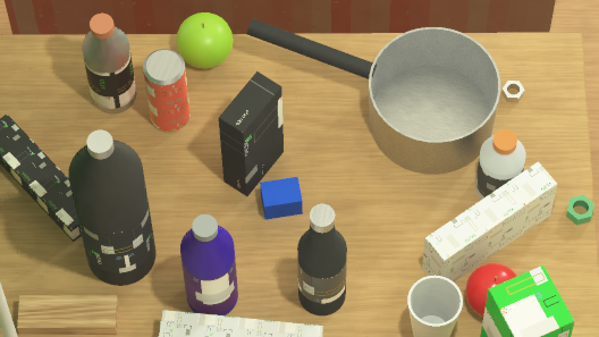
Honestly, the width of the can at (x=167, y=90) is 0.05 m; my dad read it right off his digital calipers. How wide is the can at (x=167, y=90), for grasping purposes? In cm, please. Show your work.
Physical size = 5.0 cm (as stated)
Answer: 5.0 cm
